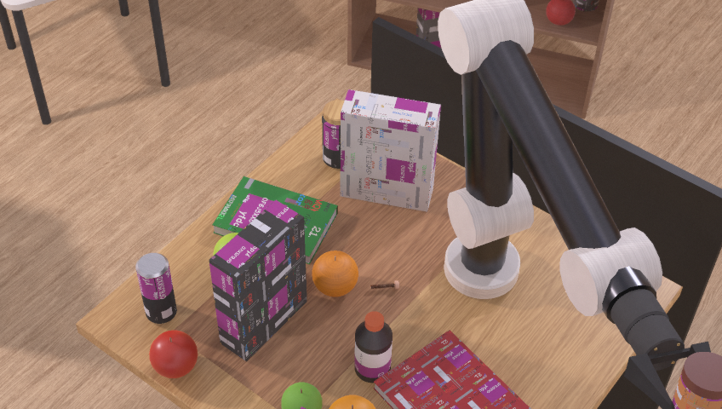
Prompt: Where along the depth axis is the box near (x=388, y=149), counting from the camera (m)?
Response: Estimated at 2m.

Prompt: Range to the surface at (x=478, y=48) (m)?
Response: The surface at (x=478, y=48) sits about 1.65m away.

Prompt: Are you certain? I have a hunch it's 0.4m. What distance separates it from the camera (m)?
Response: Depth: 1.65m.

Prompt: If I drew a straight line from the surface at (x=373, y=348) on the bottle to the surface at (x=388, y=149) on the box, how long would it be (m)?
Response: It's about 0.39m.

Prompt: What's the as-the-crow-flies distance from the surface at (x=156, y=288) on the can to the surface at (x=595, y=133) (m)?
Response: Looks like 0.85m.

